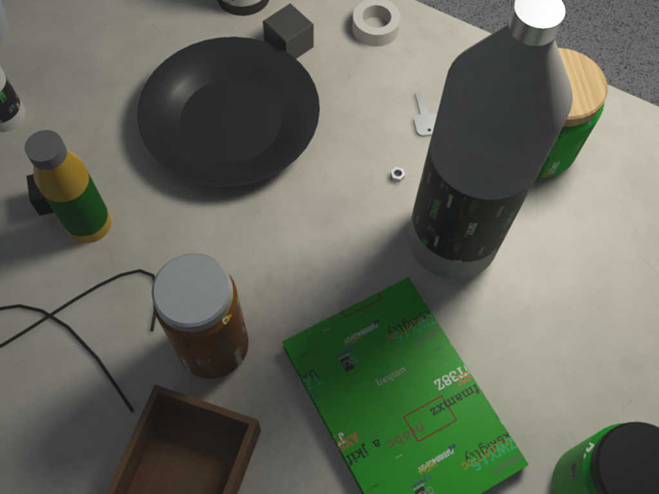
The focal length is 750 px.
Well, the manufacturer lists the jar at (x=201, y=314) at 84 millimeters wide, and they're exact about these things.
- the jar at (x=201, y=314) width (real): 84 millimeters
